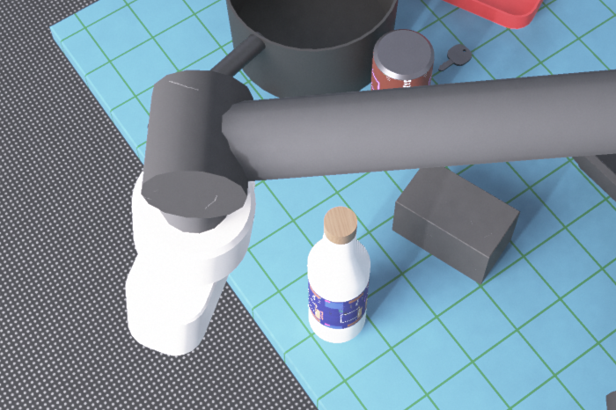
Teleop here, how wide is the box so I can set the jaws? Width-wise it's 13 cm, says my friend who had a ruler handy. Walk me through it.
Physical size ≈ 13.0 cm (from the question)
There's nothing to calculate: the width is 13.0 cm.
